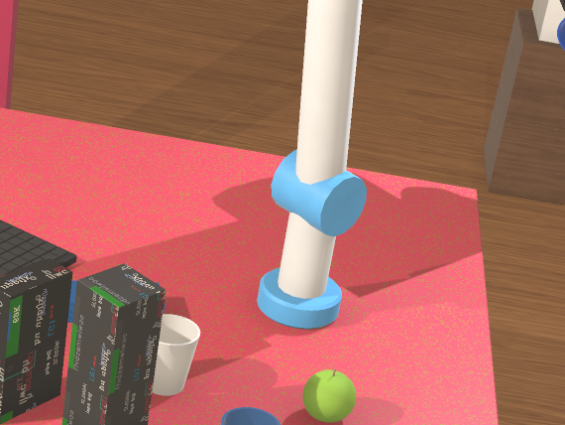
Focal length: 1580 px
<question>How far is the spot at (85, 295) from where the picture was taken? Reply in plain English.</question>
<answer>1.71 metres from the camera.</answer>
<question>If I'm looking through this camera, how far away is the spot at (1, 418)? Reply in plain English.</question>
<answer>Looks like 1.78 metres.</answer>
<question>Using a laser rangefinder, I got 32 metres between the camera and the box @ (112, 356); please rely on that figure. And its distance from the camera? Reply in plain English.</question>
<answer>Roughly 1.71 metres. The 32 metres figure must have the wrong number or unit.</answer>
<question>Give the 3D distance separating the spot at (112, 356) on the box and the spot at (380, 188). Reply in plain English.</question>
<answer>That's roughly 0.87 metres.</answer>
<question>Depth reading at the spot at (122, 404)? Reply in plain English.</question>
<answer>Depth: 1.75 metres.</answer>
